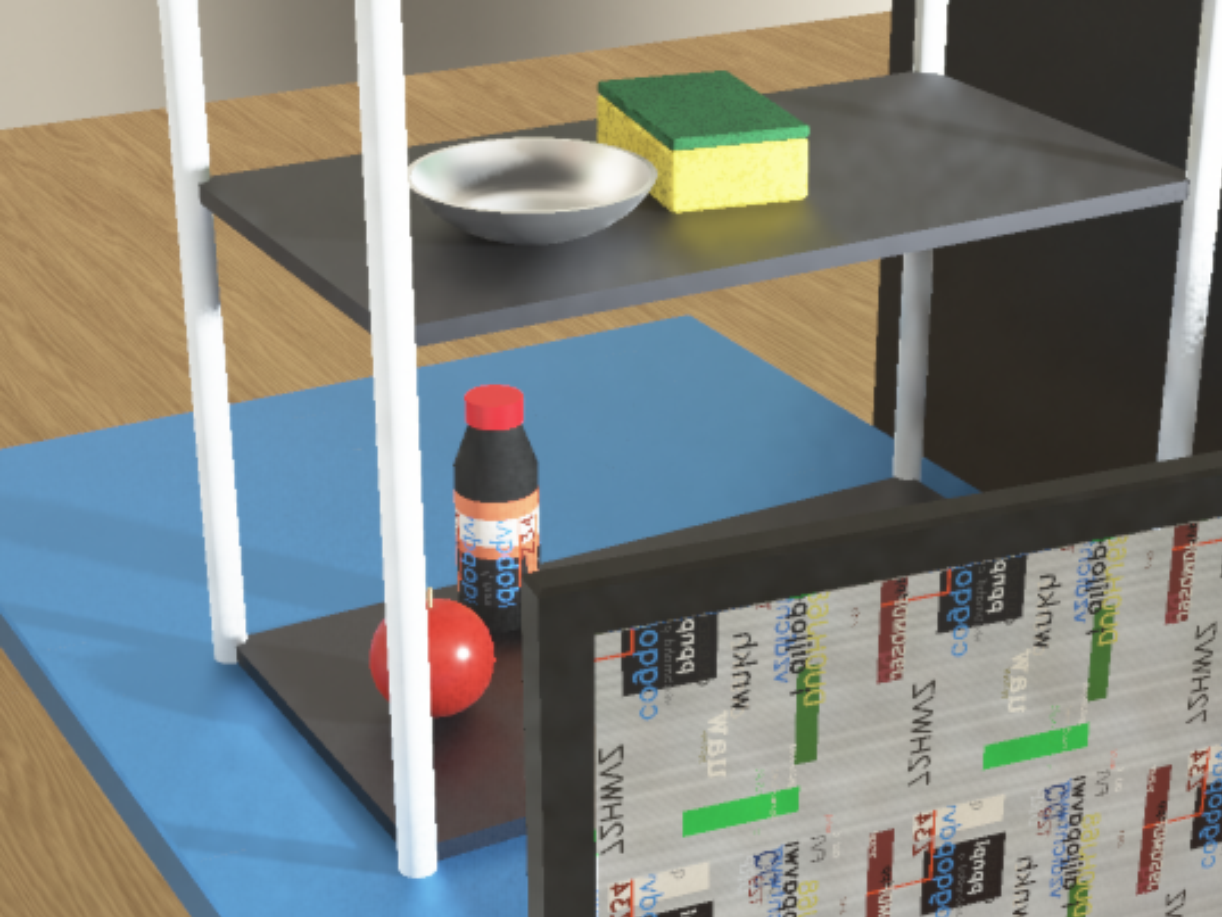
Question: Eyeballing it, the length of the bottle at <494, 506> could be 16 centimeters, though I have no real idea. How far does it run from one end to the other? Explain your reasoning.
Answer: Depth ≈ 127.7 cm
Opposite edges: (496, 385), (496, 631)
Span in pixels = 631 - 385 = 246 px
Focal length ≈ 2450 px
Actual span = depth * span in pixels / focal length = 127.7 * 246 / 2450 = 12.8 cm
